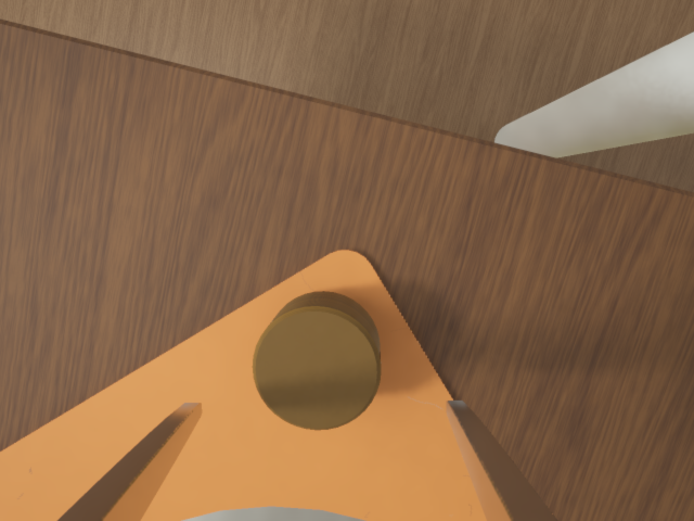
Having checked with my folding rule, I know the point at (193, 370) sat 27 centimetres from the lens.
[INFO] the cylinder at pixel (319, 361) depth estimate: 22.6 centimetres
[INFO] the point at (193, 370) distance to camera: 27 centimetres
